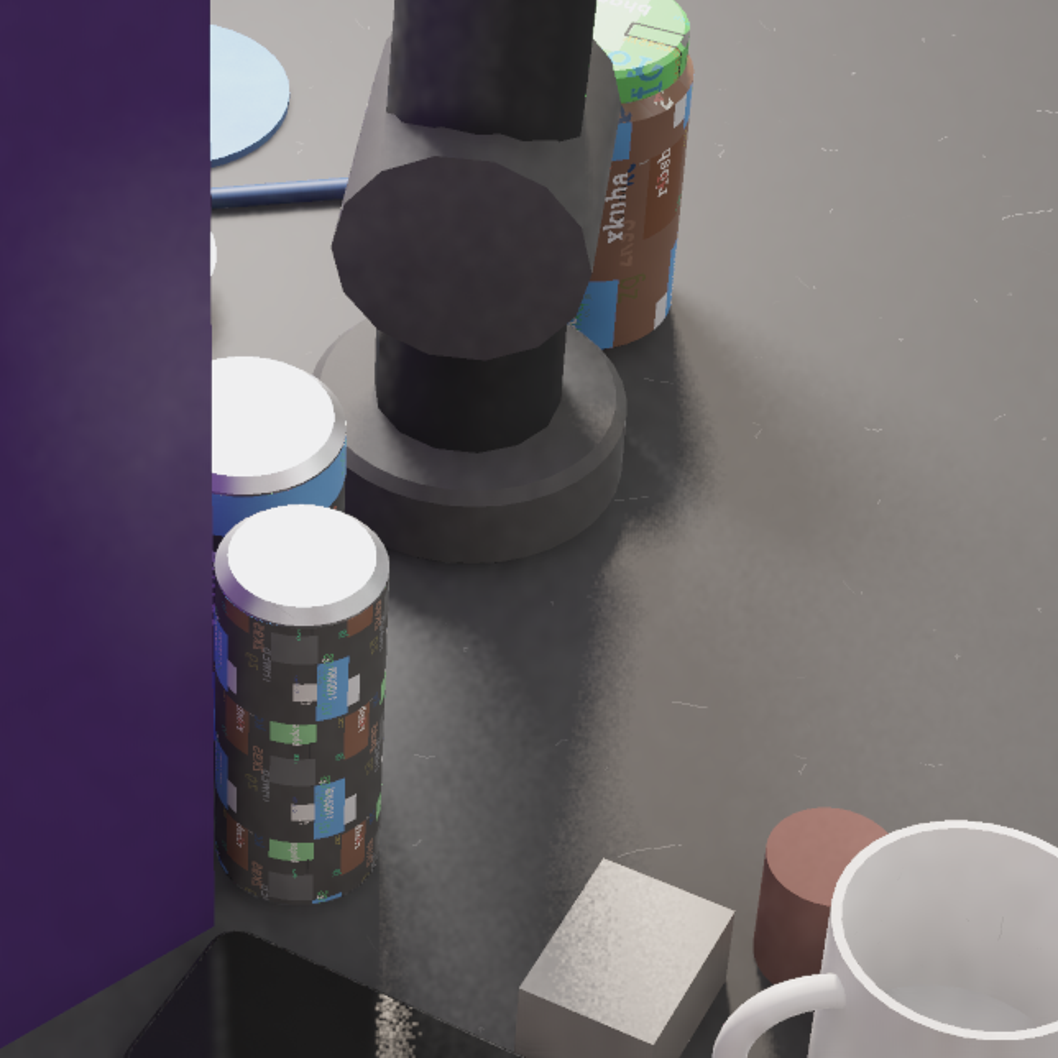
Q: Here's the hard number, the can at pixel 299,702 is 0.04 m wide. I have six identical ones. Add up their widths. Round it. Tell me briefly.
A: It works out to 0.24 m.
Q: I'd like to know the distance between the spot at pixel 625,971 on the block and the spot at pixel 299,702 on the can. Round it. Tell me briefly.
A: I get 0.1 m.
